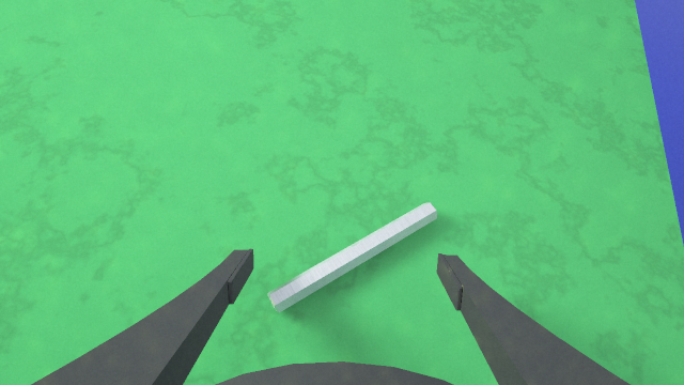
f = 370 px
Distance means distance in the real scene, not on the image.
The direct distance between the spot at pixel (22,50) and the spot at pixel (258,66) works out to 125 mm.
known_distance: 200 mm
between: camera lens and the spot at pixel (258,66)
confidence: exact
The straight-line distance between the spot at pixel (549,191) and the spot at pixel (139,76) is 207 mm.
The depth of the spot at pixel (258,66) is 200 mm.
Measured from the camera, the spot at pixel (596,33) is 237 mm away.
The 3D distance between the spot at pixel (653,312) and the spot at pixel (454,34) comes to 172 mm.
